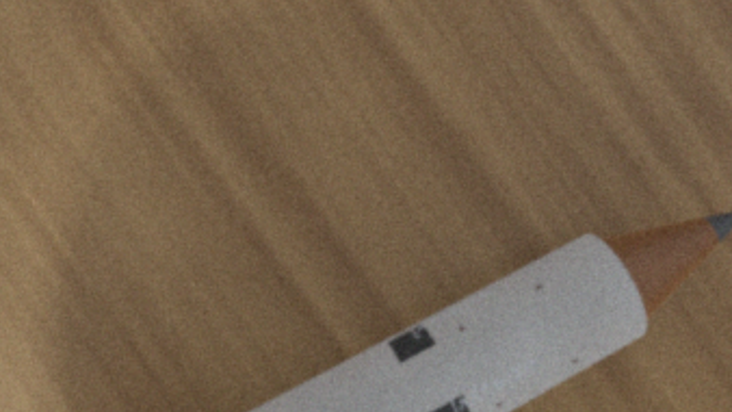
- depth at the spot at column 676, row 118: 0.141 metres
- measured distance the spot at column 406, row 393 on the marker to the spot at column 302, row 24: 0.063 metres
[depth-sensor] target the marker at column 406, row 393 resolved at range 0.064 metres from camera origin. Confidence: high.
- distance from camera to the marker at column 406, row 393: 0.064 metres
